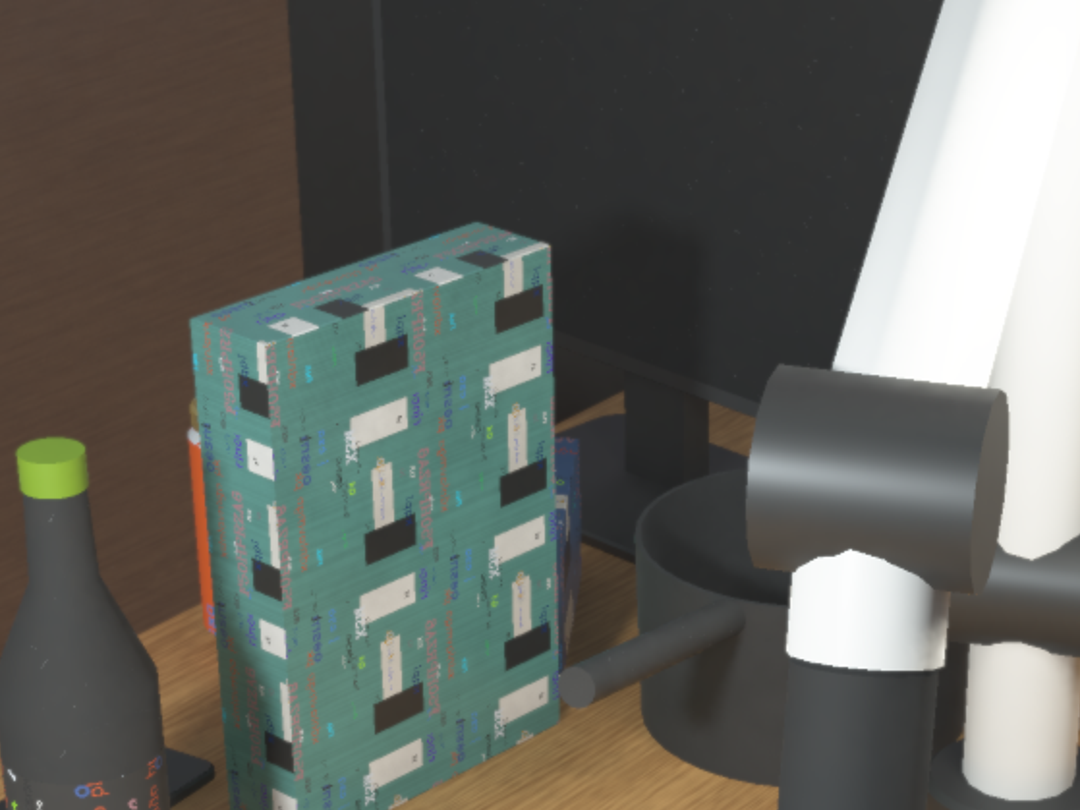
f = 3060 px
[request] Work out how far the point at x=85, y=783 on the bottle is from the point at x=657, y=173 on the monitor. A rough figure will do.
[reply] 71 centimetres
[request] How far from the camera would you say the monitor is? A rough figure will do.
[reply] 196 centimetres
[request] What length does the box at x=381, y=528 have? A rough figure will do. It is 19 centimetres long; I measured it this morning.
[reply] 19 centimetres
